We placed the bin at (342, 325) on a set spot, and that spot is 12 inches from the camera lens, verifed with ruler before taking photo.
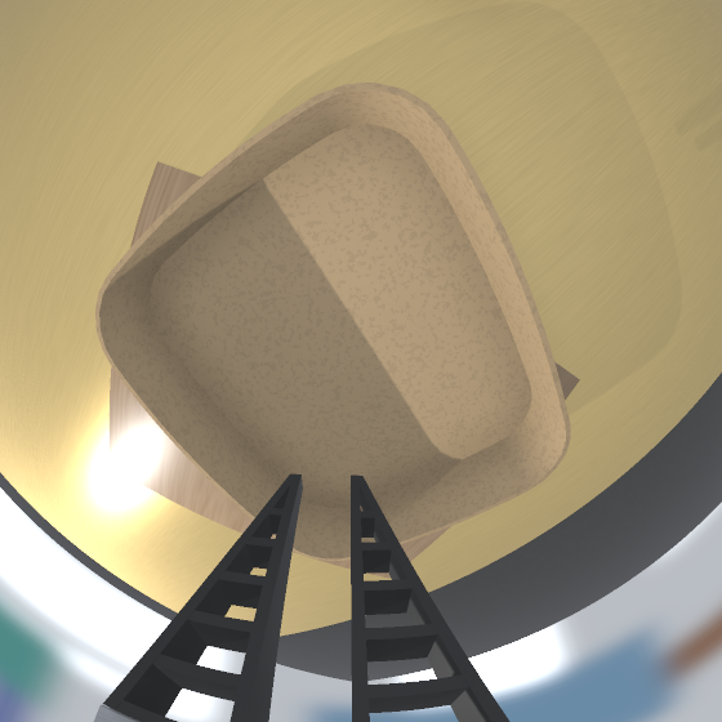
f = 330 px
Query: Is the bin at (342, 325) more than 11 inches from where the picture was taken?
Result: Yes.
